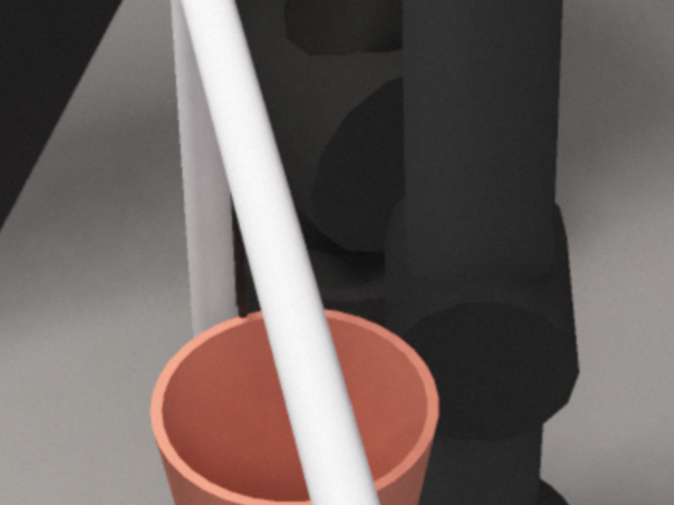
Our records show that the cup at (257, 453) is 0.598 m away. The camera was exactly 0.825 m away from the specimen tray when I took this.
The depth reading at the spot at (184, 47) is 0.591 m.
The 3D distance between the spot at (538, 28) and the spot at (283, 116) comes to 0.25 m.
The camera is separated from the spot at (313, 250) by 0.995 m.
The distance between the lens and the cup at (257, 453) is 0.598 m.
